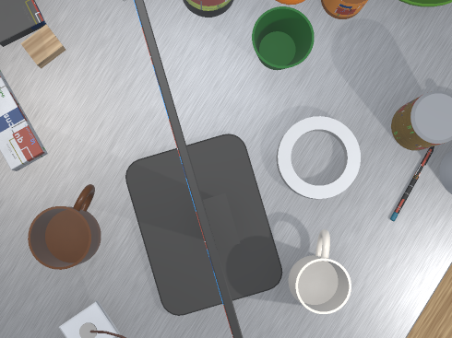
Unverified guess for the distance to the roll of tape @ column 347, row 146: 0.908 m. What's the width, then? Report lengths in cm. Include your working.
Distance ≈ 119.8 cm
Opposite edges: (289, 187), (348, 128)
Span in the image = √((348 − 289)² + (187 − 128)²) = 83 px
Focal length ≈ 900 px
Actual span = distance × span in the image / focal length = 119.8 × 83 / 900 = 11.0 cm
